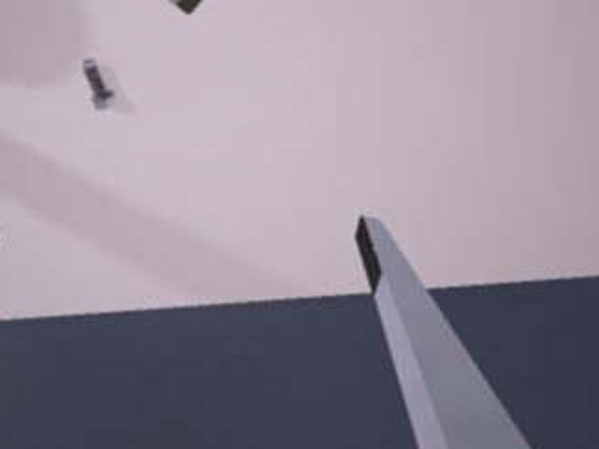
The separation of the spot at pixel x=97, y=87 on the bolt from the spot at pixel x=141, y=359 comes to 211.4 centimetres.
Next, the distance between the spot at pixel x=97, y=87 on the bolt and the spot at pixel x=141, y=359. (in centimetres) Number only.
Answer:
211.4
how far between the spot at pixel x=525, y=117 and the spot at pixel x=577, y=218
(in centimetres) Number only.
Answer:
19.7
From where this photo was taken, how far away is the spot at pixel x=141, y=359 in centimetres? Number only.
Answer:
230.6
